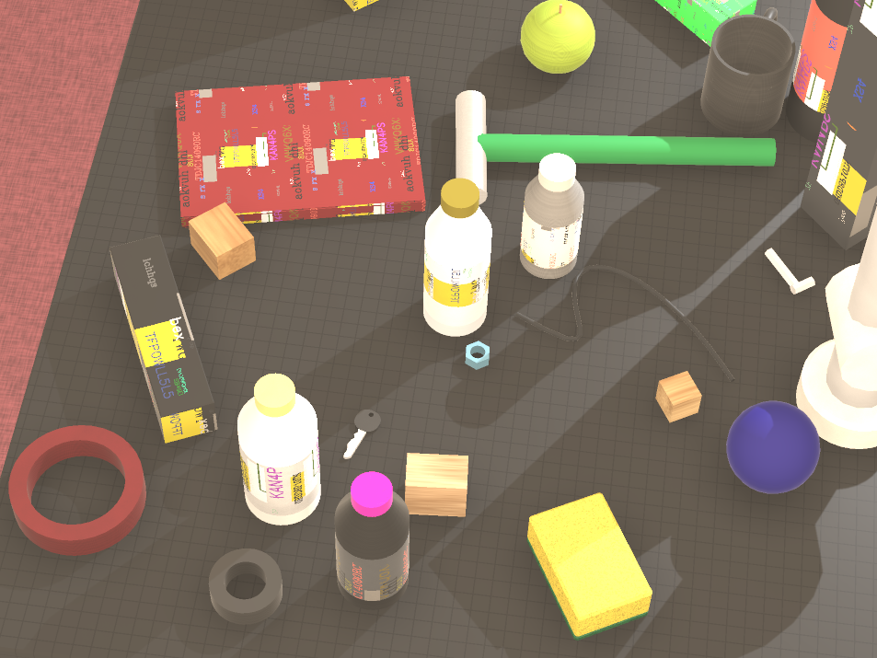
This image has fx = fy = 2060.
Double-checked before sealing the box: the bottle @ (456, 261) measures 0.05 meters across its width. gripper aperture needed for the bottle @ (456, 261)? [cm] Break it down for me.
Real size ≈ 5.0 cm (given)
So the width is 5.0 cm.
